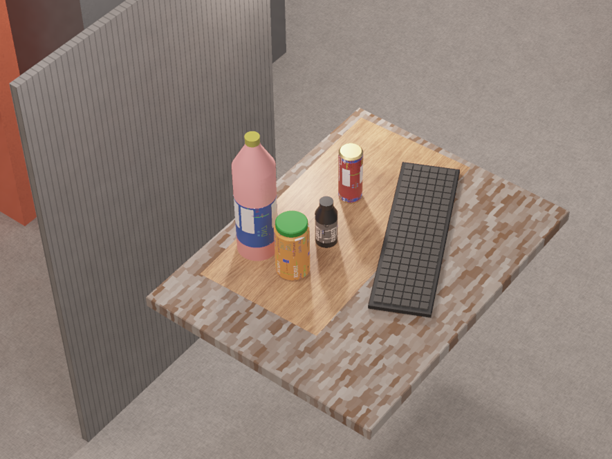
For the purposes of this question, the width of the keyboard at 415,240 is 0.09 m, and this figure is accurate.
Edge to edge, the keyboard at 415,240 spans 0.09 m.
